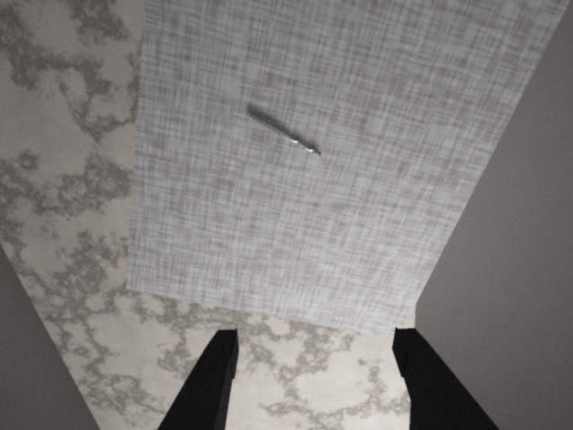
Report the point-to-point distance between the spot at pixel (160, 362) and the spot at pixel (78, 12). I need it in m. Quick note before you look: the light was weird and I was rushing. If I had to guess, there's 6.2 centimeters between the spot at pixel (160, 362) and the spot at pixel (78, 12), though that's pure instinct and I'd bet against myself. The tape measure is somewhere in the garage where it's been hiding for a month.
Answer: The distance is about 0.455 m.
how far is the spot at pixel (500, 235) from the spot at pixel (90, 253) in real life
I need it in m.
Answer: approx 1.287 m
